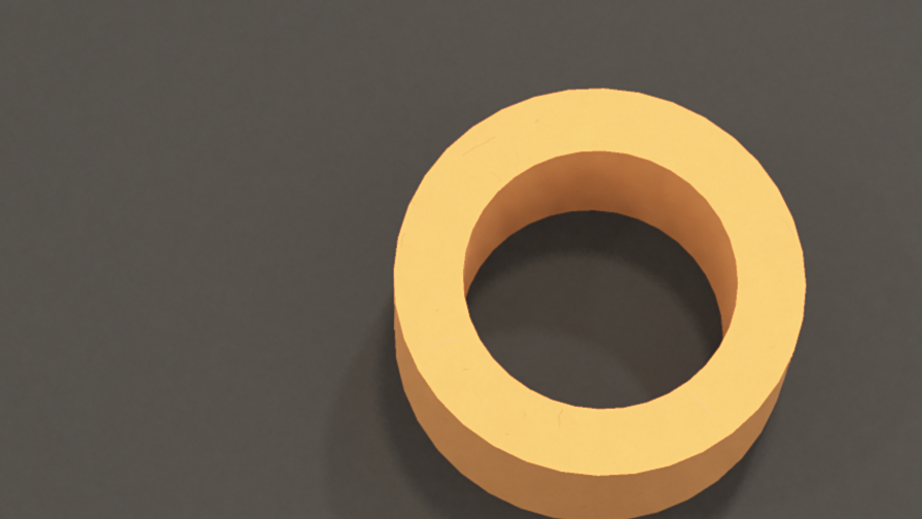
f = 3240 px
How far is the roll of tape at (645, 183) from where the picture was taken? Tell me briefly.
Looks like 38.8 centimeters.

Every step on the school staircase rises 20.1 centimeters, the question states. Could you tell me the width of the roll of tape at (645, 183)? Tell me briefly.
About 4.7 centimeters.

